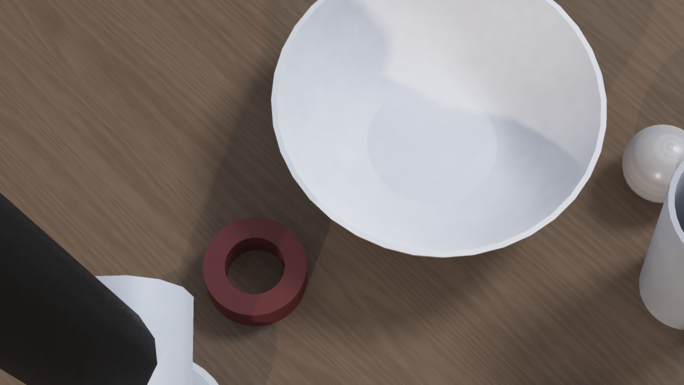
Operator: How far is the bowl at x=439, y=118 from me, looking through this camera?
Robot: about 75.9 cm
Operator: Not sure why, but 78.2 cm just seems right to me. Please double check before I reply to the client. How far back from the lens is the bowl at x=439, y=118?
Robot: about 75.9 cm
